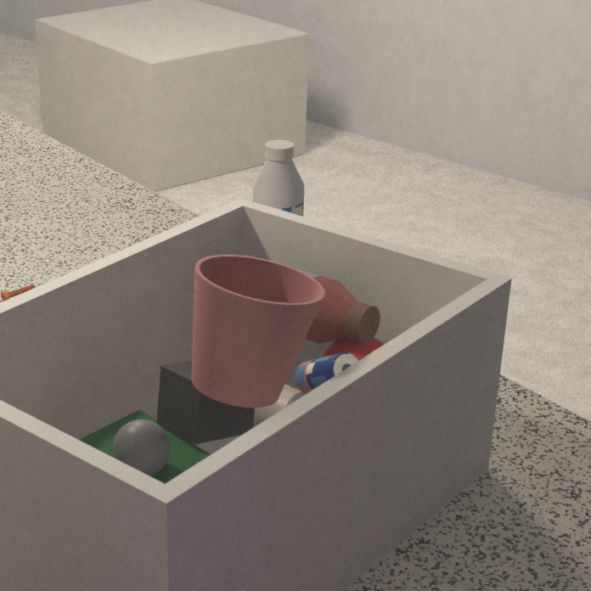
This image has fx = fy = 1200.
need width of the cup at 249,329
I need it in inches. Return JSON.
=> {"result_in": 2.9}
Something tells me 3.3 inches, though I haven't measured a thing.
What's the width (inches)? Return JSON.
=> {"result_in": 2.9}
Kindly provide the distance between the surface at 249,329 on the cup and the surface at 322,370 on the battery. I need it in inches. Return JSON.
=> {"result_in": 4.4}
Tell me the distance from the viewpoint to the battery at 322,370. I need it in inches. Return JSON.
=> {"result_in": 34.6}
